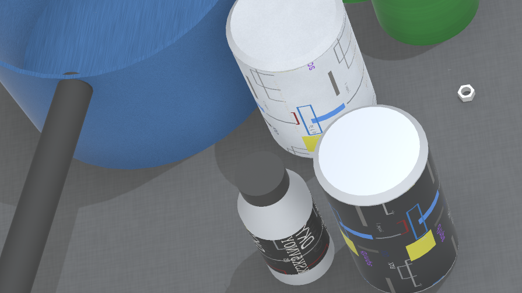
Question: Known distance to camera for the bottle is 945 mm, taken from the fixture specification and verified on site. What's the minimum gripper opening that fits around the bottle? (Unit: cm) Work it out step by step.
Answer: Distance from the camera = 94.5 cm (given)
Edges: (249, 233), (314, 201)
Span in the image = sqrt((314 - 249)^2 + (233 - 201)^2) = 72 px
Focal length ≈ 1590 px
Actual span = distance from the camera * span in the image / focal length = 94.5 * 72 / 1590 = 4.3 cm
